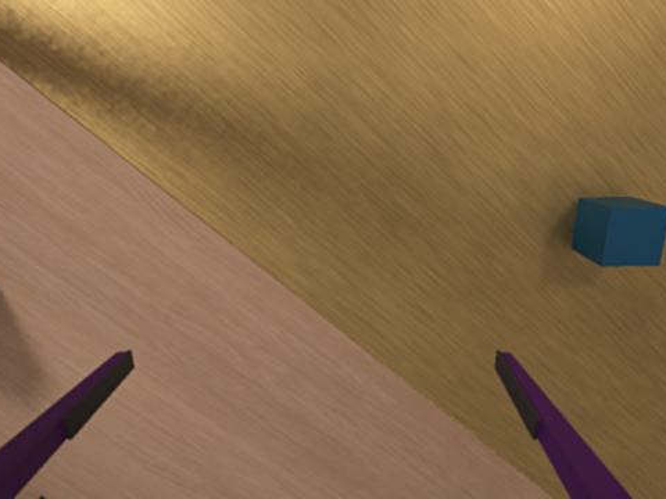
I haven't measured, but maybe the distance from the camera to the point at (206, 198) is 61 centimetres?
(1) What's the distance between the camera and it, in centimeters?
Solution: 34.3 centimetres.
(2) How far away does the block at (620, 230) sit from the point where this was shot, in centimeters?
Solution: 29.1 centimetres.
